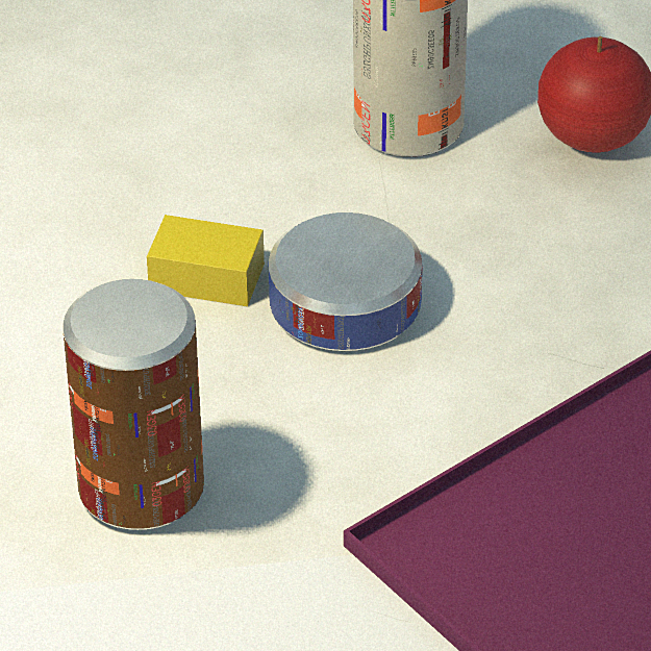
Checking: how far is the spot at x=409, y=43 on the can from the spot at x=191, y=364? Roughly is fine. 0.3 m
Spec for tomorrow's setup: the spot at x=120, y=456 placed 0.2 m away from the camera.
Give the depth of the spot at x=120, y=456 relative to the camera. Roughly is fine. 1.5 m
